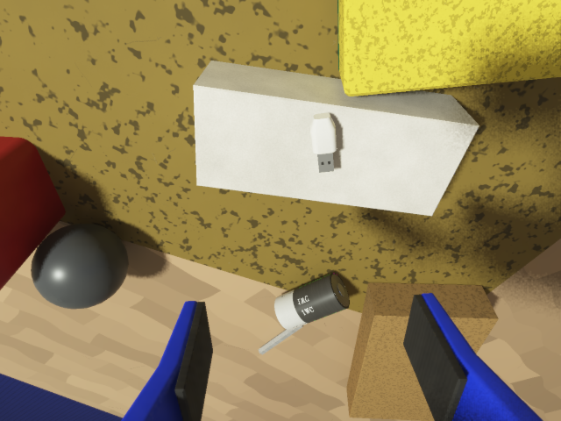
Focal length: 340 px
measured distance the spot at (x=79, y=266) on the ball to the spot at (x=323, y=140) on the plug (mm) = 194
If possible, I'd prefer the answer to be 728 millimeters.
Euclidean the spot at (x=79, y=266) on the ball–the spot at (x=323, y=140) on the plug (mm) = 194
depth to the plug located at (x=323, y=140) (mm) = 171
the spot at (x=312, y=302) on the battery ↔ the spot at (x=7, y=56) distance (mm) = 273
